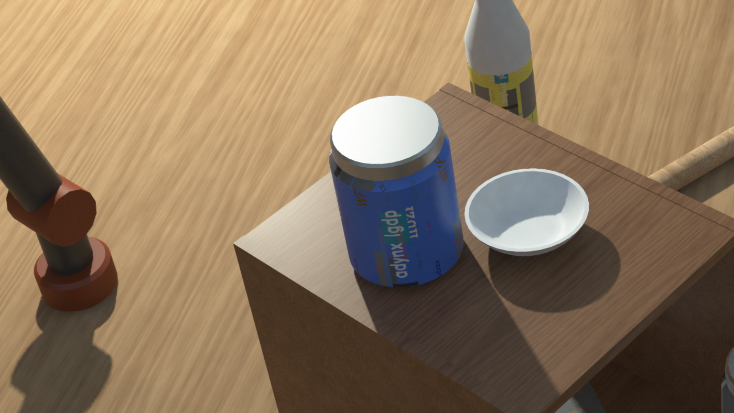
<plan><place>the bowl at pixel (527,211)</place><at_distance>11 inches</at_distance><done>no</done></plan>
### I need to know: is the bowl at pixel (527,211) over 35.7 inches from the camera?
yes

